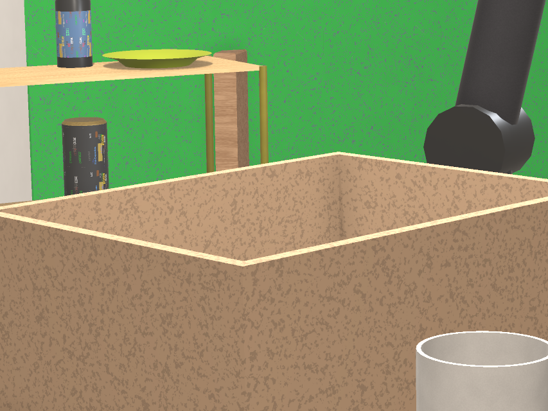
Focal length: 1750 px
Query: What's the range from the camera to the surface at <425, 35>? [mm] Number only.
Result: 4365
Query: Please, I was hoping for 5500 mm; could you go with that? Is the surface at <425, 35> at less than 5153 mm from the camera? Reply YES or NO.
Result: YES
